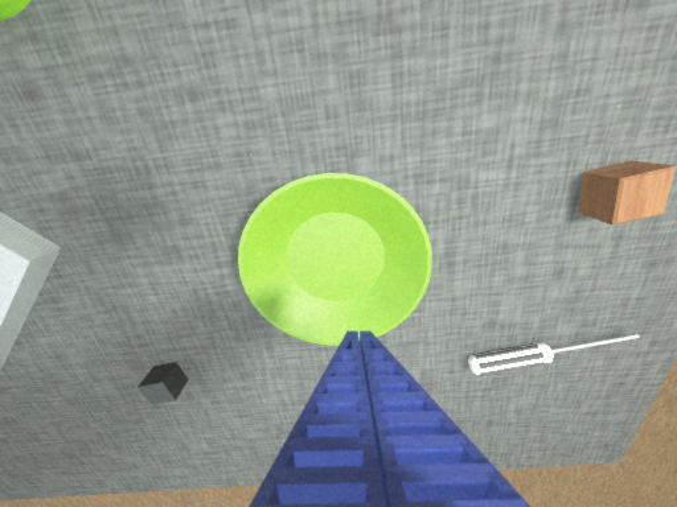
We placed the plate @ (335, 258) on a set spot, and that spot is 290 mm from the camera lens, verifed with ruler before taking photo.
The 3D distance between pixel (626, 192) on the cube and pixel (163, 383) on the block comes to 503 mm.
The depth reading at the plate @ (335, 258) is 290 mm.
